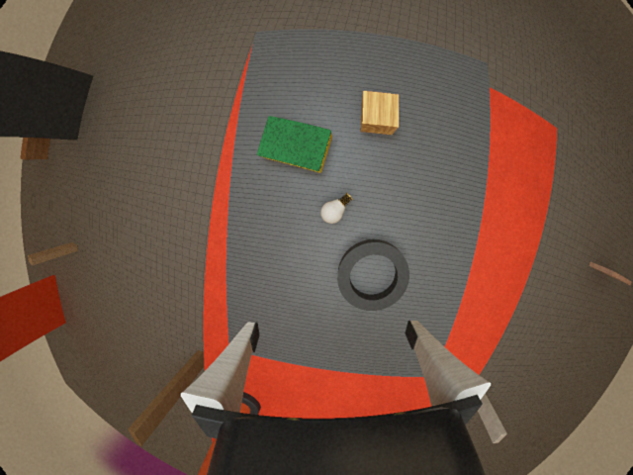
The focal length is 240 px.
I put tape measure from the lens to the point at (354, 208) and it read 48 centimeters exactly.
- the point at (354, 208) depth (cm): 48
